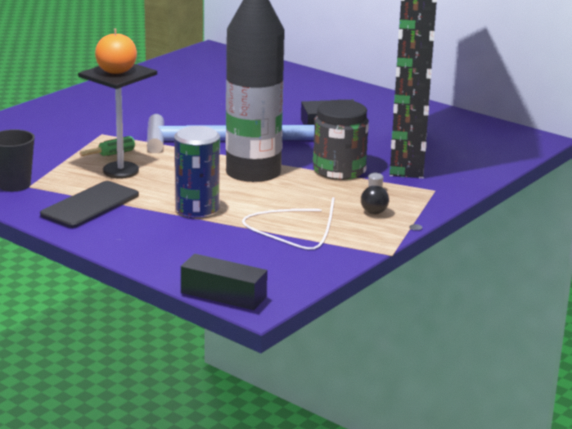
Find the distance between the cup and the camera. The depth is 1.92 m.
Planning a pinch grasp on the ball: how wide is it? Approximately 0.04 m.
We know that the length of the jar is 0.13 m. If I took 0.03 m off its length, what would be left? That comes to 0.1 m.
